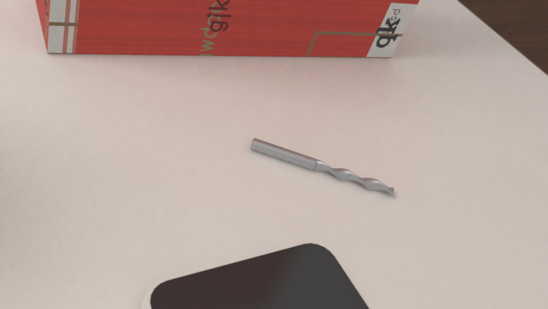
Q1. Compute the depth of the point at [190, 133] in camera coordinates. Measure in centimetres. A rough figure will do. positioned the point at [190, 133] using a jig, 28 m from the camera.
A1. About 28 centimetres, going by the photo. Is 28 m a typo?

